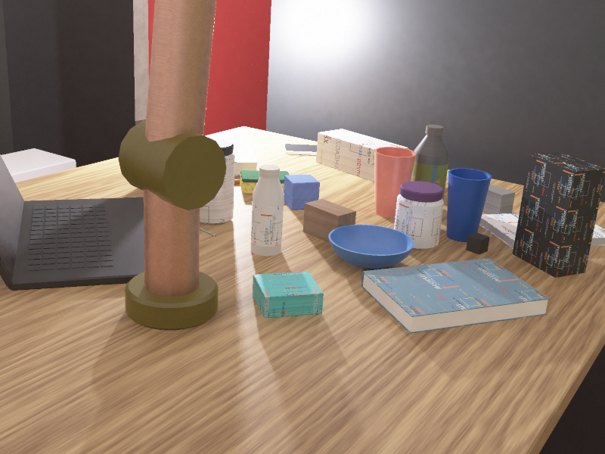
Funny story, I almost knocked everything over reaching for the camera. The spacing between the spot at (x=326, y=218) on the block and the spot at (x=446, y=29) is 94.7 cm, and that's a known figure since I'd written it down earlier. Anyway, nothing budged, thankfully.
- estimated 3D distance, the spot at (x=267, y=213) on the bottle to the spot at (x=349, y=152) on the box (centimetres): 65.5
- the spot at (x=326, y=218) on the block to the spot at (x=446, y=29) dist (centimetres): 94.7
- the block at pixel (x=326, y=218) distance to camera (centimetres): 155.6
